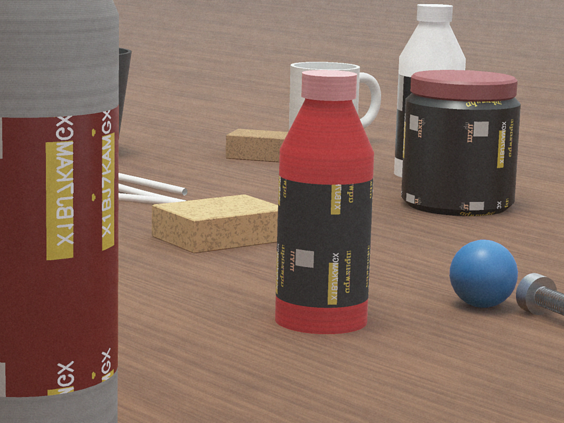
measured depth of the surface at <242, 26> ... 269.5 centimeters
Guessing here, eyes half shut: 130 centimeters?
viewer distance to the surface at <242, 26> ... 269.5 centimeters
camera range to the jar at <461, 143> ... 108.7 centimeters
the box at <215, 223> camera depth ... 97 centimeters
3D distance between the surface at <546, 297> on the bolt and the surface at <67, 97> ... 37.8 centimeters
